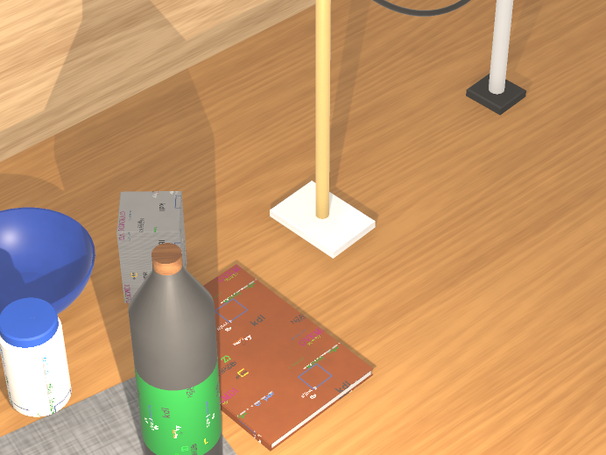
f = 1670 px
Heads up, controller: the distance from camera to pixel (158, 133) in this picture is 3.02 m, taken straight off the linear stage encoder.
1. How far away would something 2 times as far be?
That would be 6.04 m.
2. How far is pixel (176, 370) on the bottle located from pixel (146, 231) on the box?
Straight line: 0.38 m.
